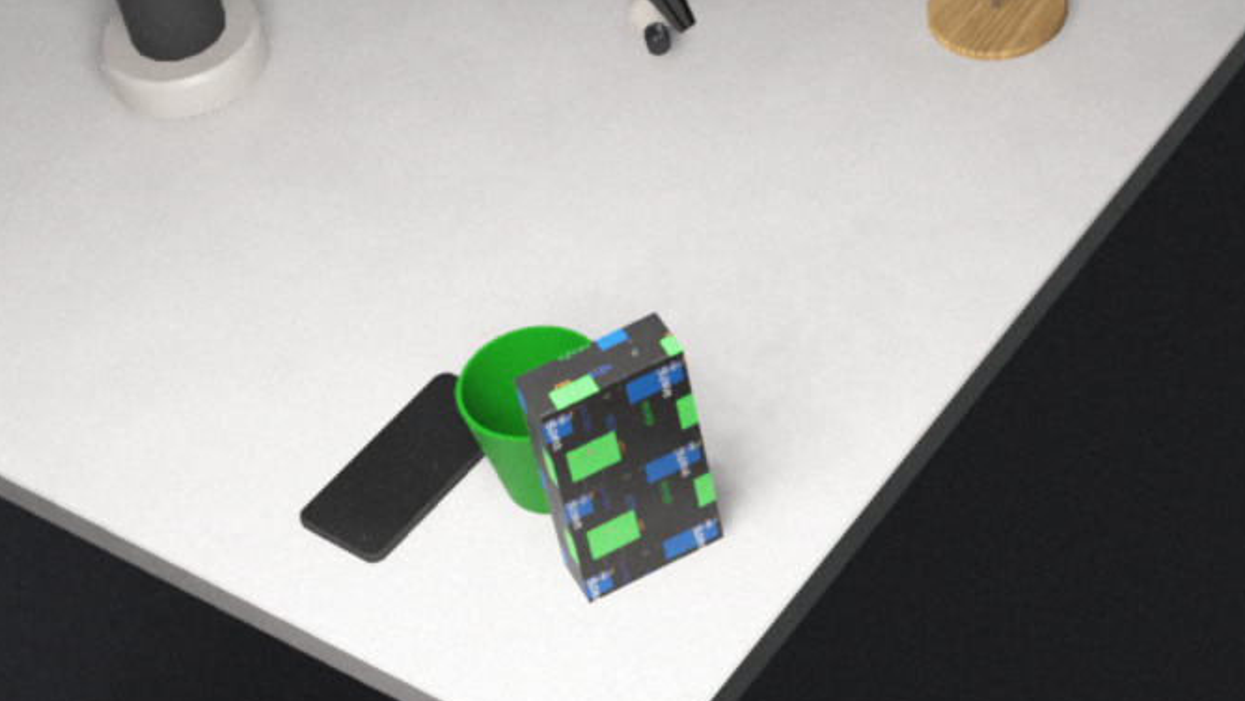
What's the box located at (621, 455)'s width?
Approx. 0.1 metres
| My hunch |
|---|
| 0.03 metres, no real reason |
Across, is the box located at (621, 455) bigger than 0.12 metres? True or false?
False
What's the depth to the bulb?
Approx. 2.37 metres
